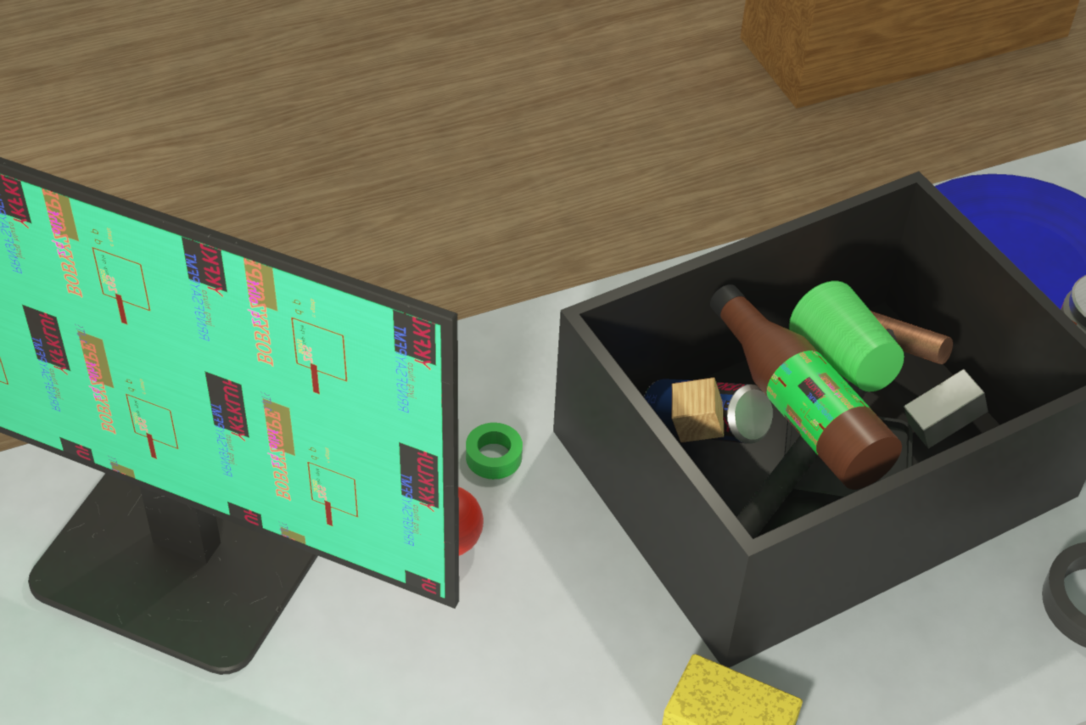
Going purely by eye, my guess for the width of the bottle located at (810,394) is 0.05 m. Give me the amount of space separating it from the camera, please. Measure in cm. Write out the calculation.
Real span ≈ 5.9 cm
Edges: (775, 406), (825, 360)
Span in pixels = √((825 − 775)² + (406 − 360)²) = 68 px
Focal length ≈ 1700 px
Depth = focal length × real span ÷ span in pixels = 1700 × 5.9 ÷ 68 = 147.5 cm
